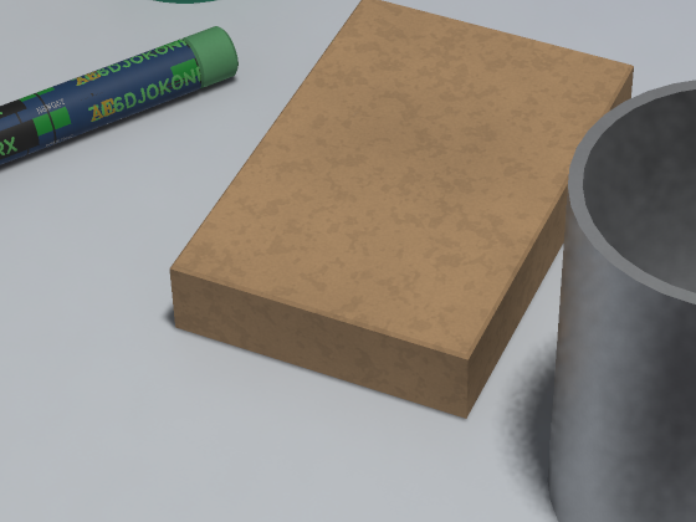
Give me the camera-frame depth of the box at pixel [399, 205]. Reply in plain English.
Approximately 22.3 inches.

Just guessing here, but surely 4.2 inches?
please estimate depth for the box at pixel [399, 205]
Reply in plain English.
Close to 22.3 inches.

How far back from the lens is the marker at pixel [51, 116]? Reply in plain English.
The marker at pixel [51, 116] sits about 24 inches away.

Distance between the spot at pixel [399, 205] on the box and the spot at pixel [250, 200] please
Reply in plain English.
Roughly 1.5 inches.

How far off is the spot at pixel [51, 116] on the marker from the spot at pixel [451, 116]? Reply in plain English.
Roughly 4.2 inches.

